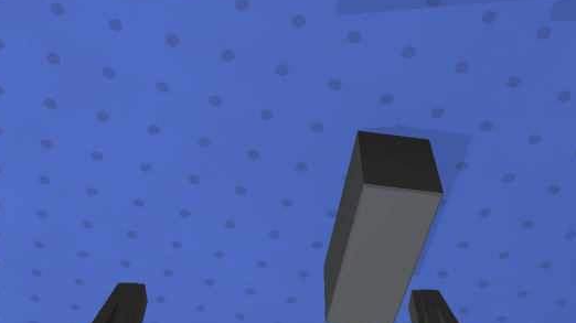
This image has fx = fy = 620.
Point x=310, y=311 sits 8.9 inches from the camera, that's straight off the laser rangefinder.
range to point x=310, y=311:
8.9 inches
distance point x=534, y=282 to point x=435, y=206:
3 inches
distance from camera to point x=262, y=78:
6.5 inches
